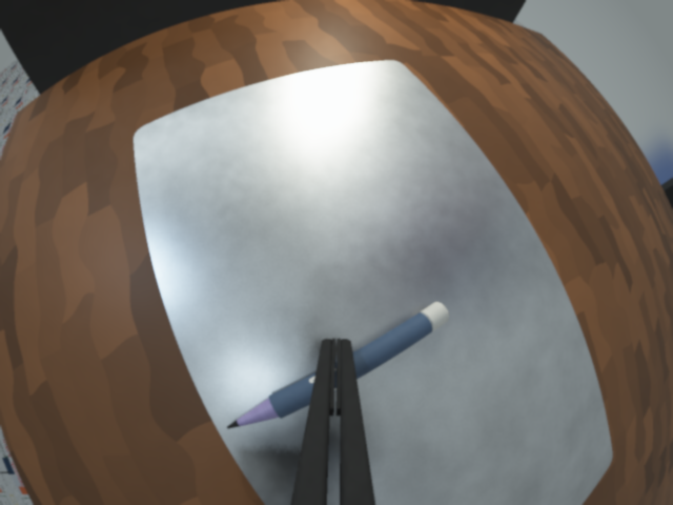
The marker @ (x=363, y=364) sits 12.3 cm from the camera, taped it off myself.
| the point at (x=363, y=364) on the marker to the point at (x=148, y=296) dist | 12 cm |
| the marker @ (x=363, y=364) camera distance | 12.3 cm |
